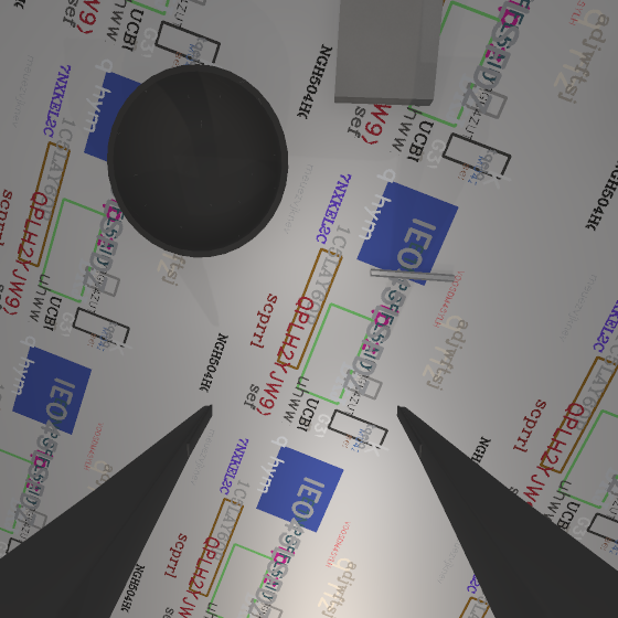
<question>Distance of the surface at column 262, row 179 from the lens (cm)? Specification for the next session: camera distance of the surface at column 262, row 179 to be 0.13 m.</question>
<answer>17.1 centimetres</answer>
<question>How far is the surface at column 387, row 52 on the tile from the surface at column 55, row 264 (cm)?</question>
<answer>21 centimetres</answer>
